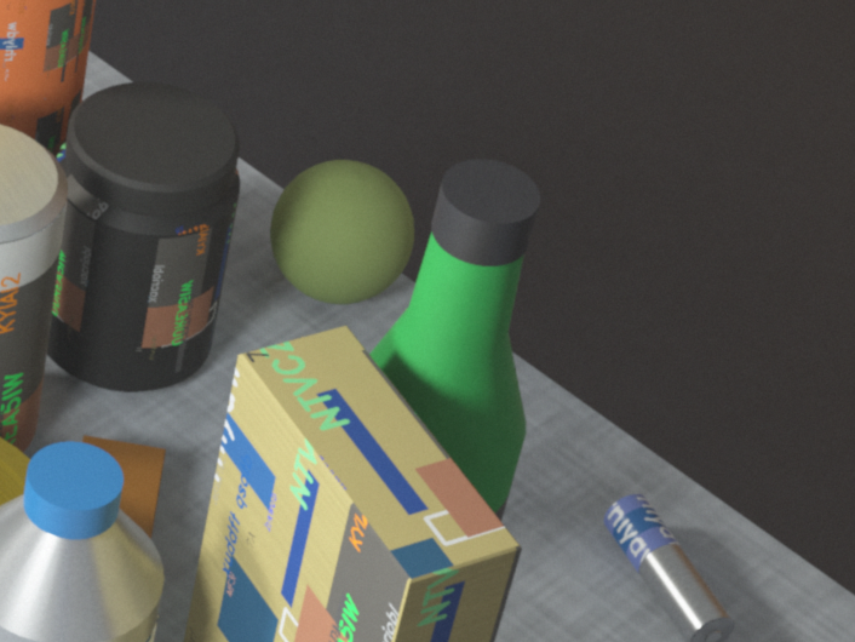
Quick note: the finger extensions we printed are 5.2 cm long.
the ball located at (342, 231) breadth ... 5.6 cm
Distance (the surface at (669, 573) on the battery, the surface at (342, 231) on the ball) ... 18.6 cm
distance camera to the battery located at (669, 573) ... 114.4 cm
